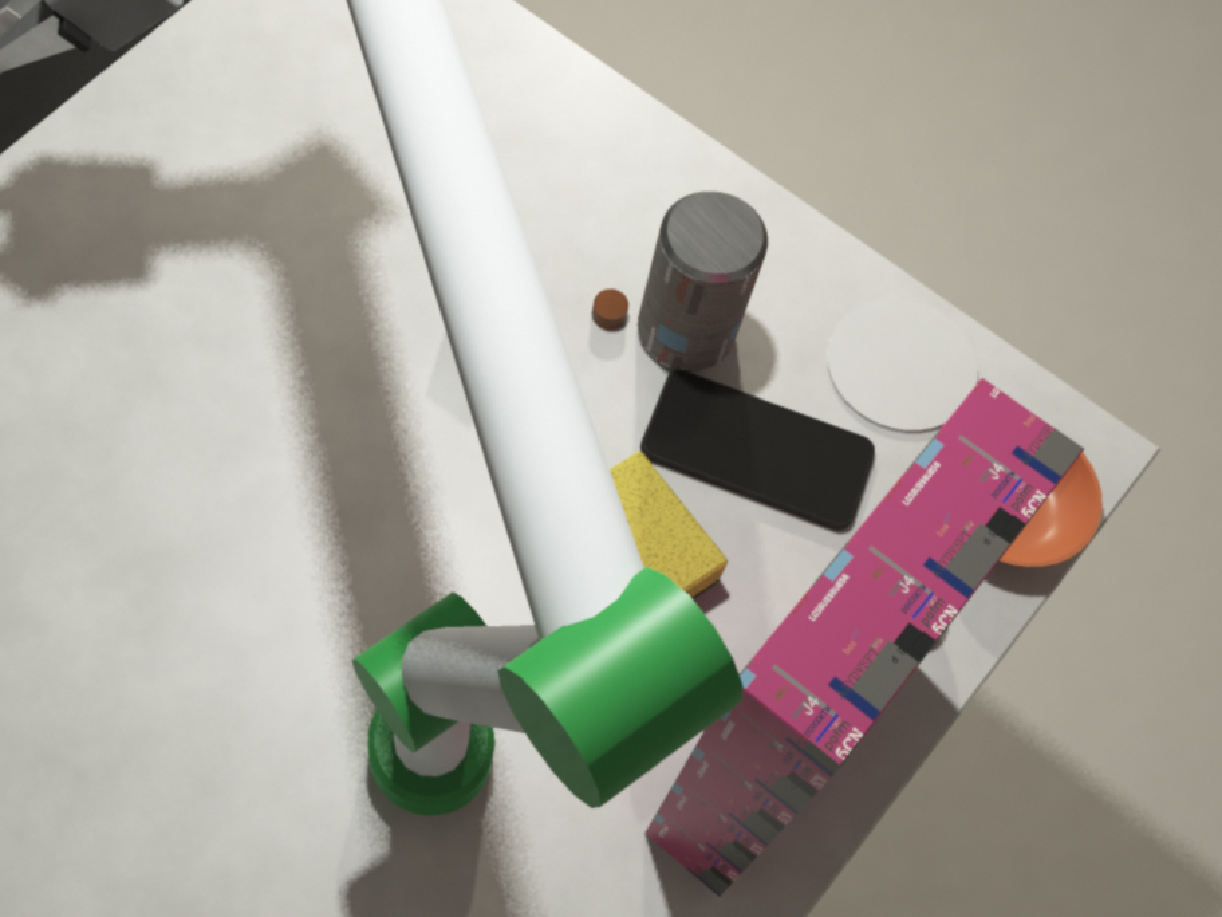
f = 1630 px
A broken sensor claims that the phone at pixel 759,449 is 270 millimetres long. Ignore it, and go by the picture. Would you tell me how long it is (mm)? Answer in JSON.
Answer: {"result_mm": 140}
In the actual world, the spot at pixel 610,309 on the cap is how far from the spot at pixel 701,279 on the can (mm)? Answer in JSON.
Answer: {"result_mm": 118}
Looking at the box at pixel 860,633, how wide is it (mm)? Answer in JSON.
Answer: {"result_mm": 54}
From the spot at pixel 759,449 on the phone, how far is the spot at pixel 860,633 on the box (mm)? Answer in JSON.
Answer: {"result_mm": 366}
